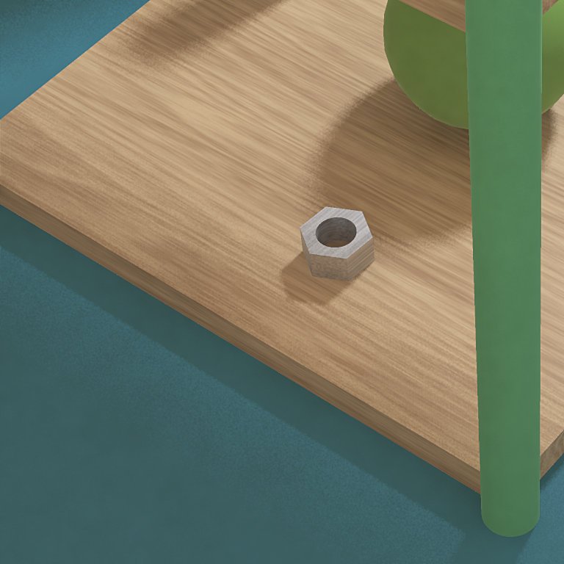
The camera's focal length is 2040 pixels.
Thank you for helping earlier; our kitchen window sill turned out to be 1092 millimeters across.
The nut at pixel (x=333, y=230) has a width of 27 millimeters.
